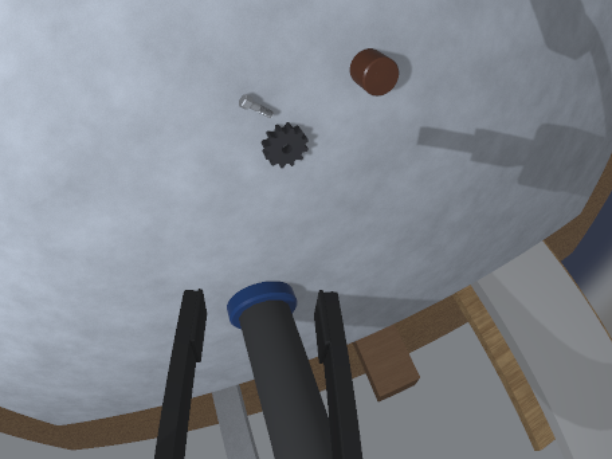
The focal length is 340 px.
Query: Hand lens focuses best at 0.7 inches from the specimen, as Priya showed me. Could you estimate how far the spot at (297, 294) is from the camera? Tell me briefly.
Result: Measured from the camera, the spot at (297, 294) is 17.8 inches away.
